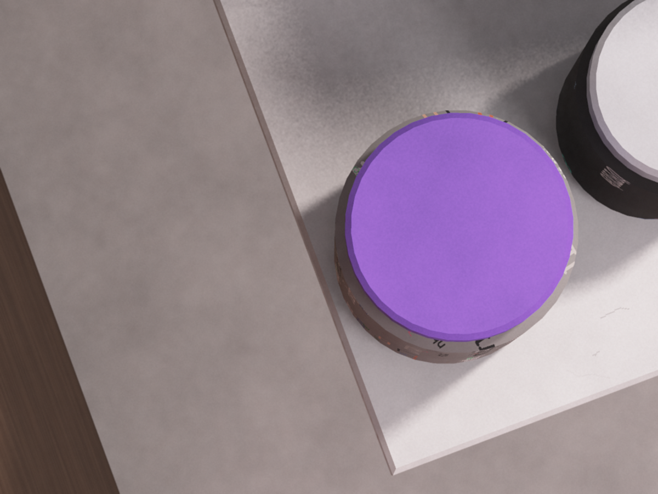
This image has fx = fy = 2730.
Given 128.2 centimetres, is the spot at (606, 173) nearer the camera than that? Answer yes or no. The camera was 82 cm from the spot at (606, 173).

yes

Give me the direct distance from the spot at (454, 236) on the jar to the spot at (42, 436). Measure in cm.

50.9 centimetres

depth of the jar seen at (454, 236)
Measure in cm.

78.1 centimetres

